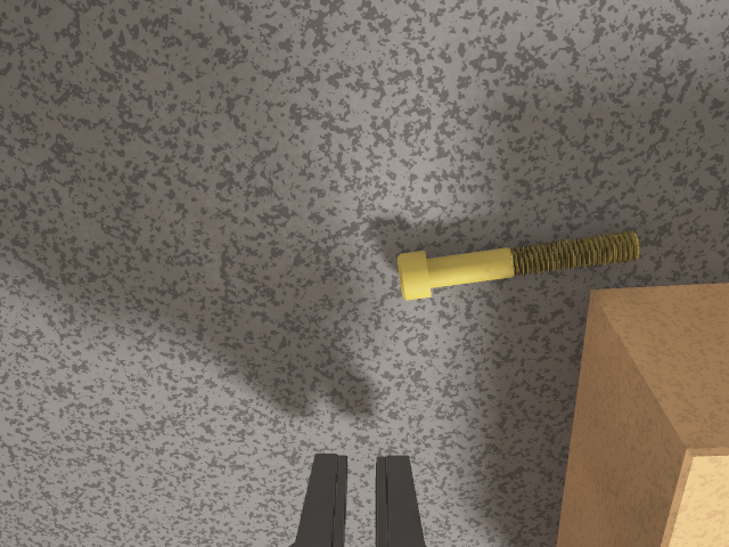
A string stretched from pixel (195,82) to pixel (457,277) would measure 2.3 in.
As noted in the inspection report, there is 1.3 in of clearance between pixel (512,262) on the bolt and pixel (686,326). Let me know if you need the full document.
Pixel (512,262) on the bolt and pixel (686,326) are 1.3 in apart.
